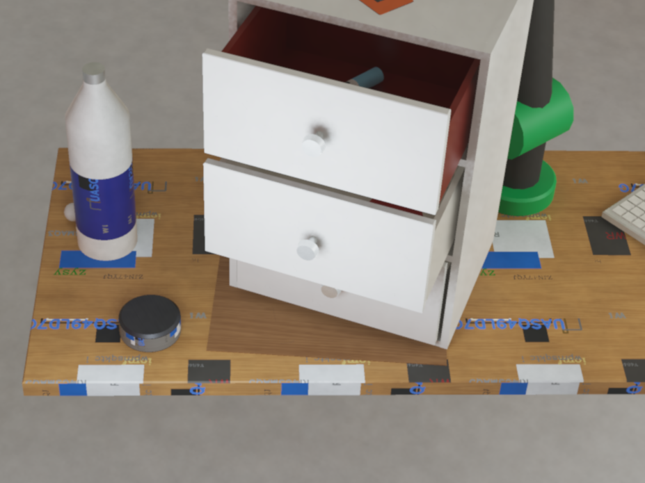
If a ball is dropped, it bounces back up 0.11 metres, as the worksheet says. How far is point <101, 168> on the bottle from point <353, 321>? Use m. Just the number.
0.41
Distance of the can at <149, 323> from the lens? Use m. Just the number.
1.91
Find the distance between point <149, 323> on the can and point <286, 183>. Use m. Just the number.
0.34
